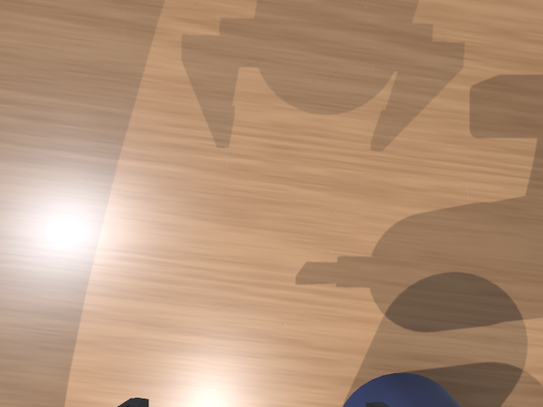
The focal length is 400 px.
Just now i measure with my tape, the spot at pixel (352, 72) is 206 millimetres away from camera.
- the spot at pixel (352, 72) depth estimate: 206 millimetres.
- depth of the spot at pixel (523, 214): 213 millimetres.
